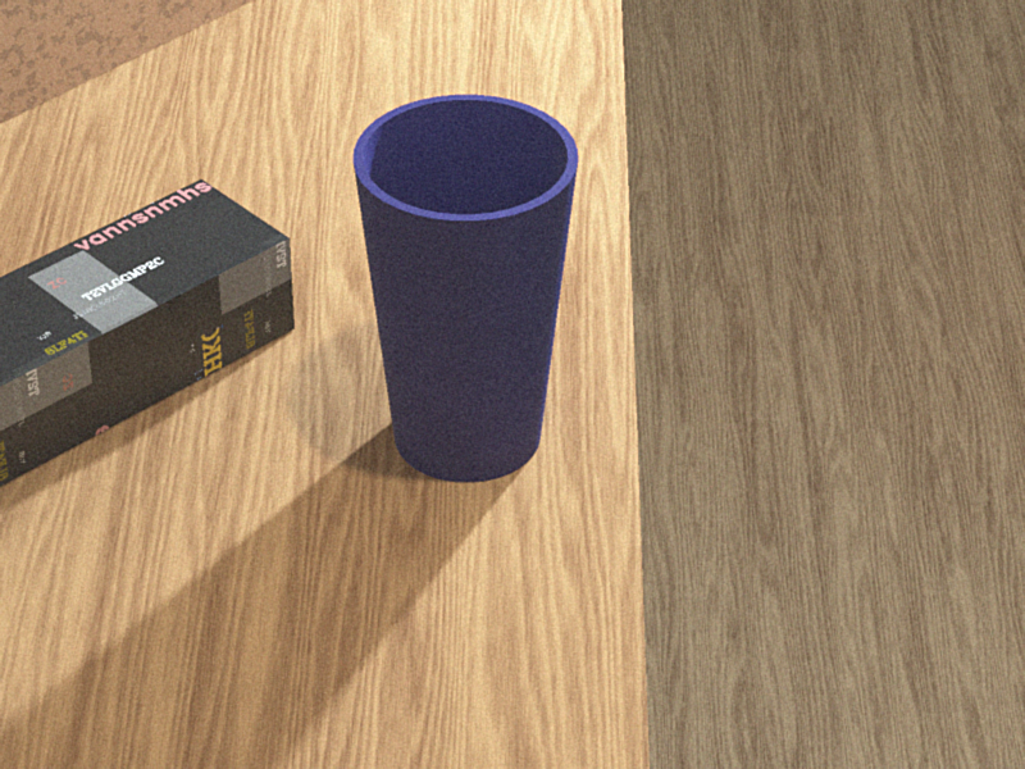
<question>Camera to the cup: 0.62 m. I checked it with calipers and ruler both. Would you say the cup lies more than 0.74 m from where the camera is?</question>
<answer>No.</answer>
